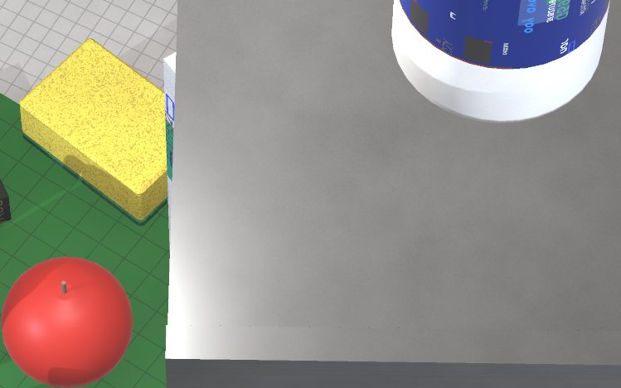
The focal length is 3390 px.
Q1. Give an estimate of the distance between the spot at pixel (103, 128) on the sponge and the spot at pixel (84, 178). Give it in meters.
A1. About 0.04 meters apart.

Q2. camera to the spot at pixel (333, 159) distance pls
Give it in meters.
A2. Roughly 1.38 meters.

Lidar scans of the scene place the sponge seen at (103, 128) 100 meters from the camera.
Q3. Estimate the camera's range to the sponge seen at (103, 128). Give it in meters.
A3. Roughly 1.97 meters. The 100 meters figure must have the wrong number or unit.

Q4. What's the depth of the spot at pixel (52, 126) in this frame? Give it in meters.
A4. It's 1.97 meters away.

